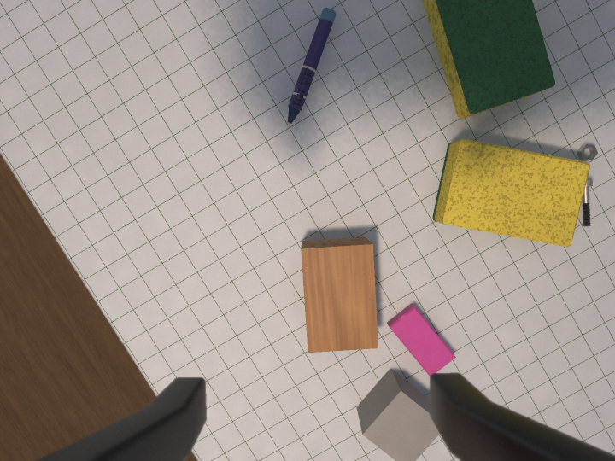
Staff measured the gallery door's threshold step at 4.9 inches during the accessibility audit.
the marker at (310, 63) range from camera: 15.4 inches
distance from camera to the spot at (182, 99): 16 inches
